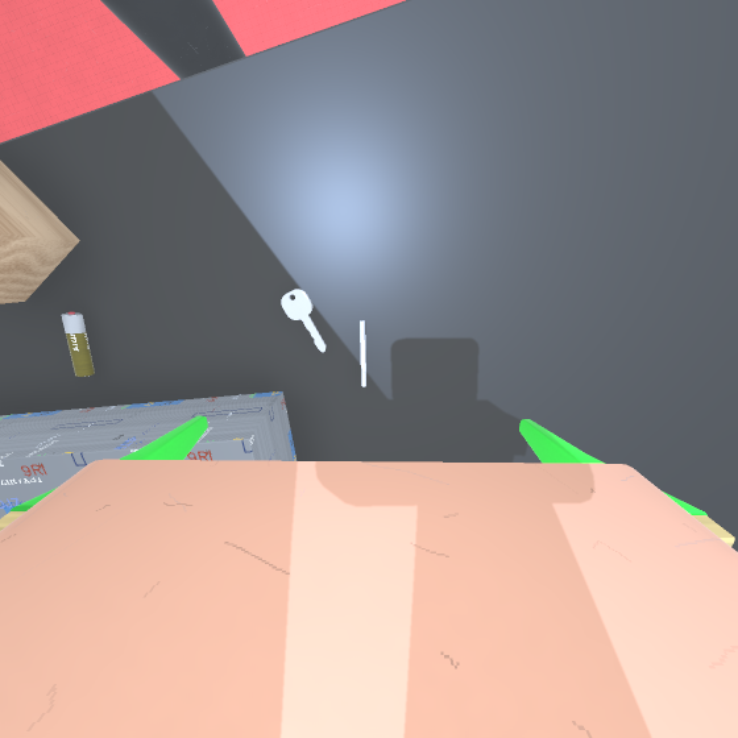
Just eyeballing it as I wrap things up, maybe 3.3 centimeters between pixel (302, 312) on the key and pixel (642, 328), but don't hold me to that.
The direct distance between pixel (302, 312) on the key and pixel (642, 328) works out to 23.7 centimeters.
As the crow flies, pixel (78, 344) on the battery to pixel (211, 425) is 11.9 centimeters.
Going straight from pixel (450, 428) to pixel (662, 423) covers 16.4 centimeters.
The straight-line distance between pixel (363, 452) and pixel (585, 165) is 24.1 centimeters.
